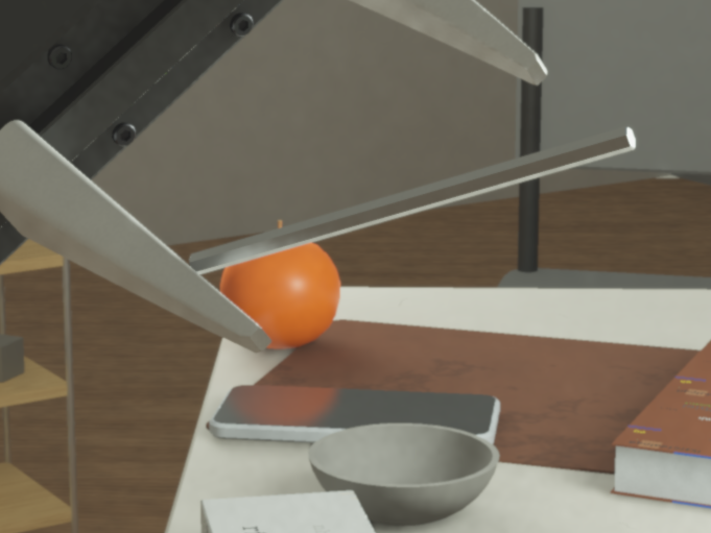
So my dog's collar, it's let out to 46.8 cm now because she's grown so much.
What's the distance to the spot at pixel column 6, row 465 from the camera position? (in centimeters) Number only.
280.8
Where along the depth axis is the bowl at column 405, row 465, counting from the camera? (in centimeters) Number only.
96.2
